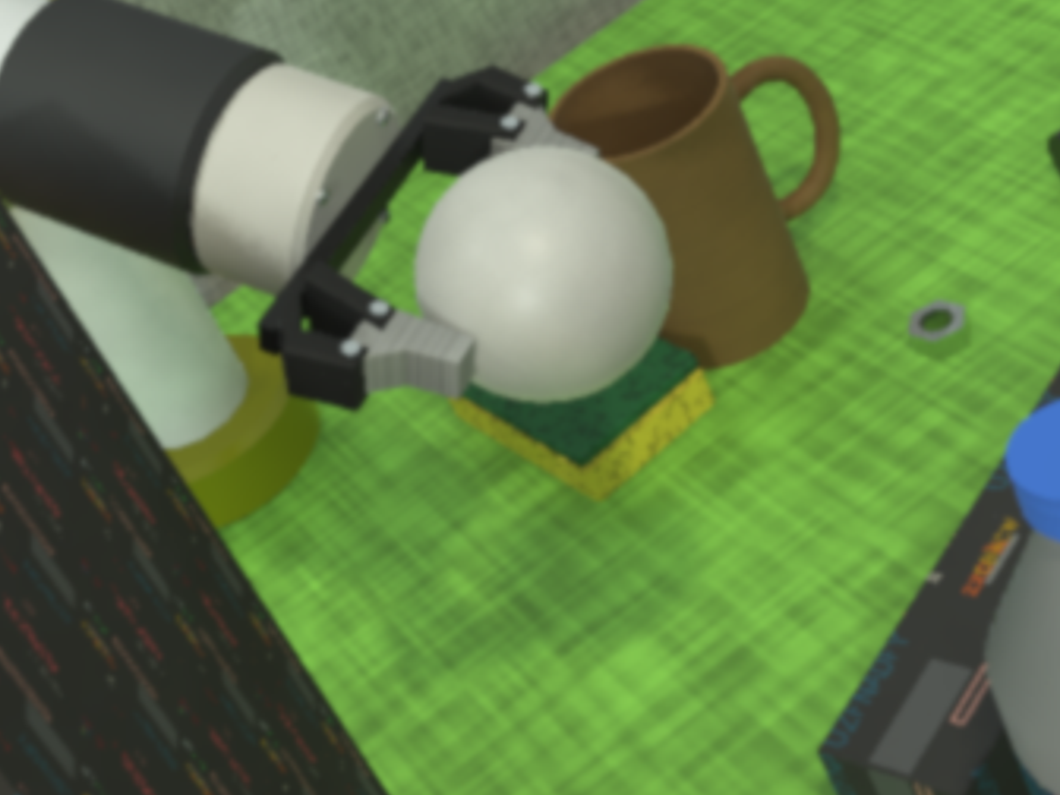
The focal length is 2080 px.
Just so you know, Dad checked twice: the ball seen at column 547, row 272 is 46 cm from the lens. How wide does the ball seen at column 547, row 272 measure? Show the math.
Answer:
Distance ≈ 46.0 cm (given)
Endpoints: (464, 333), (646, 197)
Size in the image = √((646 - 464)² + (333 - 197)²) = 227 px
Physical size = distance · size in the image / focal length = 46.0 · 227 / 2080 = 5.0 cm
